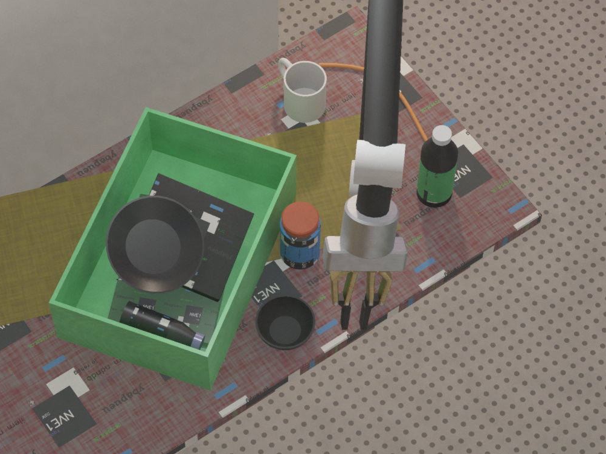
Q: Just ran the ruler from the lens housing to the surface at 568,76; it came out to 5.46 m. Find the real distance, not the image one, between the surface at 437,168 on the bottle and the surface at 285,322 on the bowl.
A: 0.44 m
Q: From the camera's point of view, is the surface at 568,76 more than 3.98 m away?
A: Yes
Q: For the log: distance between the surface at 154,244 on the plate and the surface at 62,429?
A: 0.41 m
